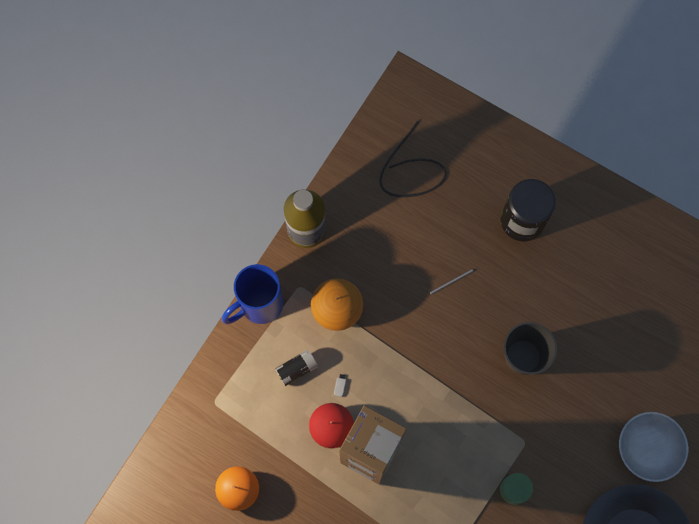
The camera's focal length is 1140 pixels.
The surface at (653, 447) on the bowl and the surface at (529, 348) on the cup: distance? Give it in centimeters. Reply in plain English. Going straight from the surface at (653, 447) on the bowl to the surface at (529, 348) on the cup covers 25 cm.
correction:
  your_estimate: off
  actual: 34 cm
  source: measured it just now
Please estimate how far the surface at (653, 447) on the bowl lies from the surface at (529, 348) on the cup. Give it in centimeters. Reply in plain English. The straight-line distance between the surface at (653, 447) on the bowl and the surface at (529, 348) on the cup is 34 cm.
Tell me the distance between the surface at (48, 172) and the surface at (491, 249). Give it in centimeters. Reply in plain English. The vector from the surface at (48, 172) to the surface at (491, 249) has a length of 159 cm.
